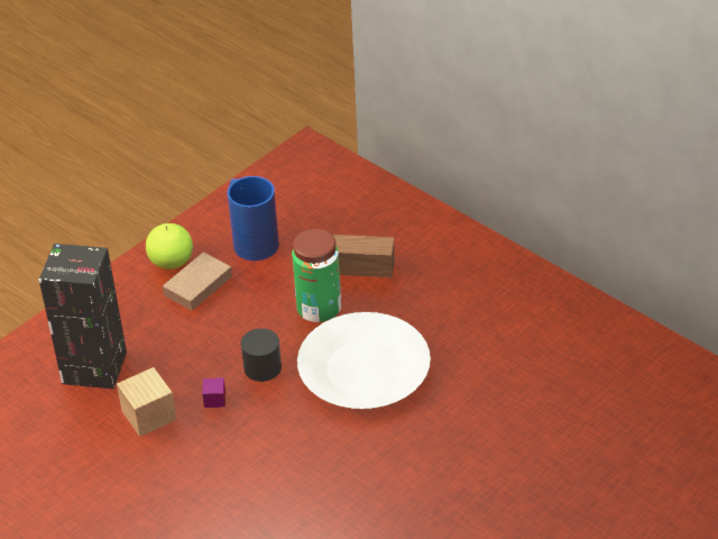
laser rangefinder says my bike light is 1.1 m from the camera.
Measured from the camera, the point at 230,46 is 4.42 m away.
